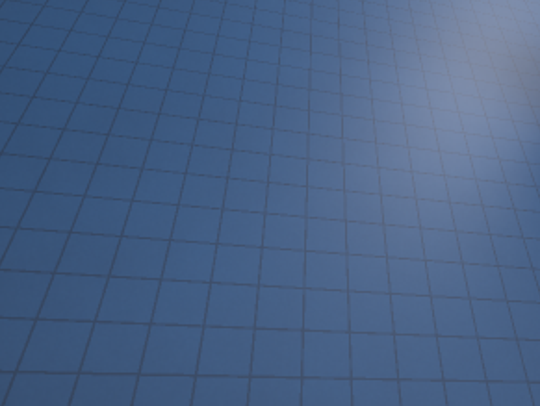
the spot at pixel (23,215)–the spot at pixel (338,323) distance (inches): 3.1
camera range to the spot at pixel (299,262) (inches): 5.3
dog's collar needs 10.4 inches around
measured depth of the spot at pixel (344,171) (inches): 6.2
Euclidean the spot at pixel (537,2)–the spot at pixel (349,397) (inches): 9.2
